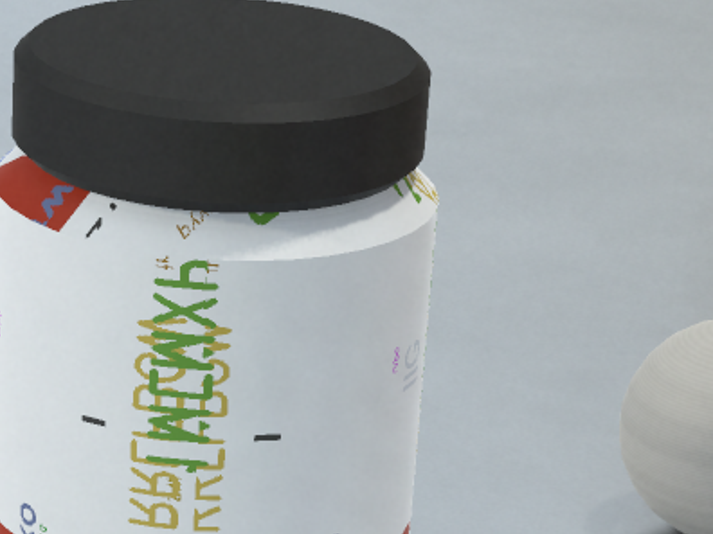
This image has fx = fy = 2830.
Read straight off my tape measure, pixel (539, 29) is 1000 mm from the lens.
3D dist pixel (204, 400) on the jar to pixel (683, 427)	162 mm.
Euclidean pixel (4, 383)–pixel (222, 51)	67 mm.
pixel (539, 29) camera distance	1000 mm.
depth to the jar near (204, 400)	454 mm.
